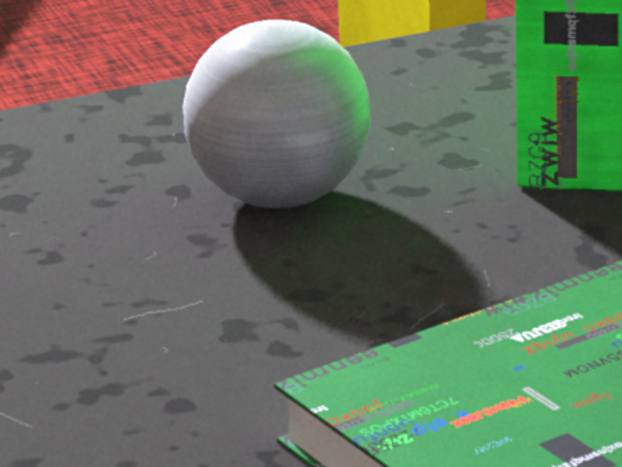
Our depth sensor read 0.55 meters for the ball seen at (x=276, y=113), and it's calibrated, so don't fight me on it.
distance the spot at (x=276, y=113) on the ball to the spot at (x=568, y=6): 0.06 meters
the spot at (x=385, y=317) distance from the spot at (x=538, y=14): 0.07 meters
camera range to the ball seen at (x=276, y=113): 0.55 meters
